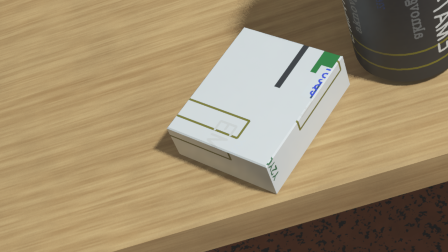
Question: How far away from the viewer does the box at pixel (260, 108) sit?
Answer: 20.1 in.

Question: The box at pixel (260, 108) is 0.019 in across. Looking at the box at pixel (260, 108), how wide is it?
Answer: Roughly 2.9 in. The 0.019 in figure must have the wrong number or unit.

